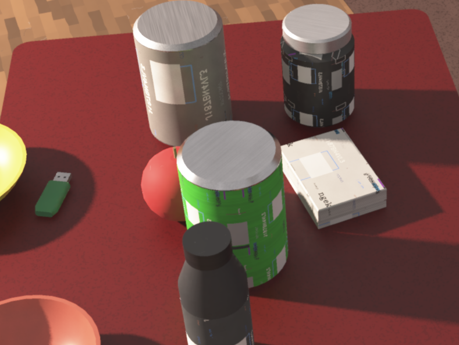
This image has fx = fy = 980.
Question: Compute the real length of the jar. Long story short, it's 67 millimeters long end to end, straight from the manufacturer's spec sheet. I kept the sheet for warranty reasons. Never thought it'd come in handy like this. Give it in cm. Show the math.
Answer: Real size ≈ 6.7 cm (your figure)
No estimate is needed, so the answer is 6.7 cm.
